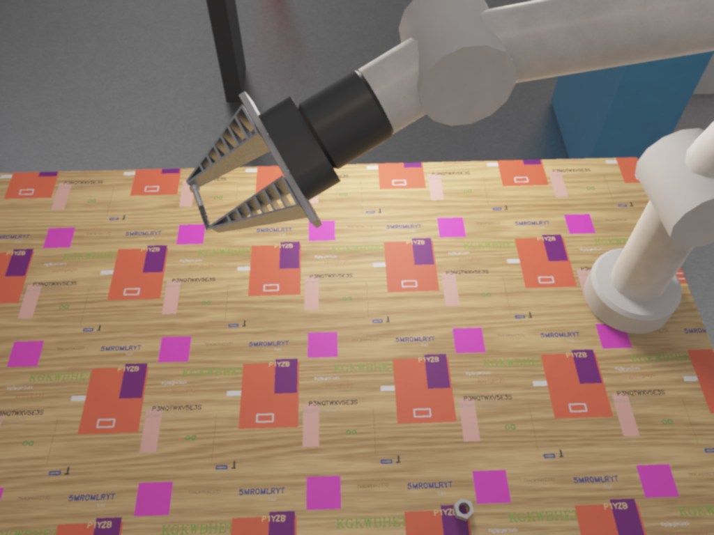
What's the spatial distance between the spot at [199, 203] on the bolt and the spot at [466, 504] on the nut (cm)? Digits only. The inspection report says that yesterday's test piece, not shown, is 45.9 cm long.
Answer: 35.7
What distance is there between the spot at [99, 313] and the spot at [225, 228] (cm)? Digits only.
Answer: 29.2
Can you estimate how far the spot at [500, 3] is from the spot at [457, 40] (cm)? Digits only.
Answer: 241.7
